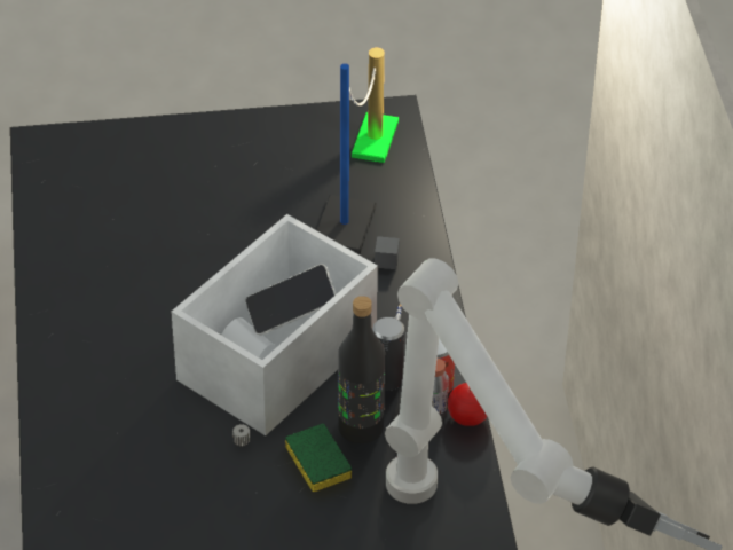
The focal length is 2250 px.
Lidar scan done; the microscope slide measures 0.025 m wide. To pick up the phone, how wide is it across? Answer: 0.07 m
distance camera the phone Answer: 3.84 m from the camera.
